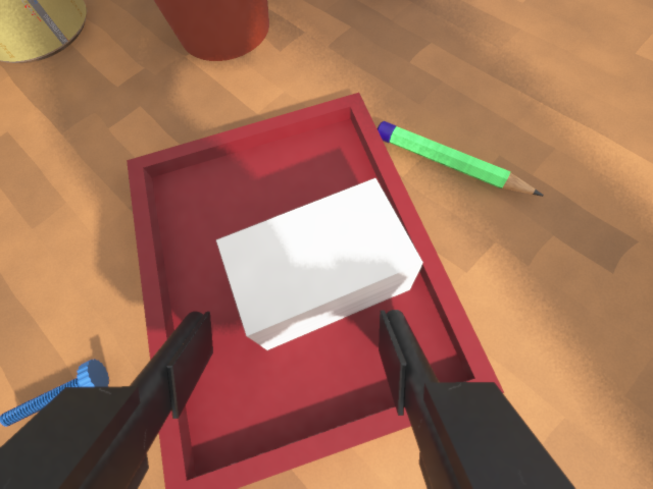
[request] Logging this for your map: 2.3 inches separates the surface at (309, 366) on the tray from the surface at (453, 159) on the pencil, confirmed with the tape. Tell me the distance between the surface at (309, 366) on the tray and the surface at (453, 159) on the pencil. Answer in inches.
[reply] 2.3 inches.
